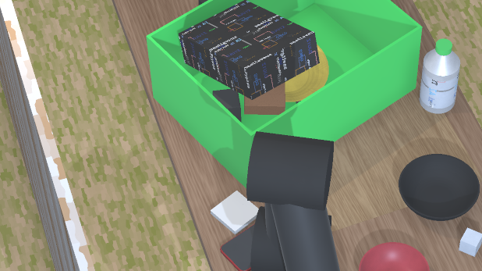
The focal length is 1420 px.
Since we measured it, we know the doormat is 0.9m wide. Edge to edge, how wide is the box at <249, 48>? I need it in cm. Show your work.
Distance ≈ 256.2 cm
Edge pixels: (203, 72), (298, 25)
Span in the image = √((298 - 203)² + (72 - 25)²) = 106 px
True span = distance × span in the image / focal length = 256.2 × 106 / 1420 = 19.1 cm
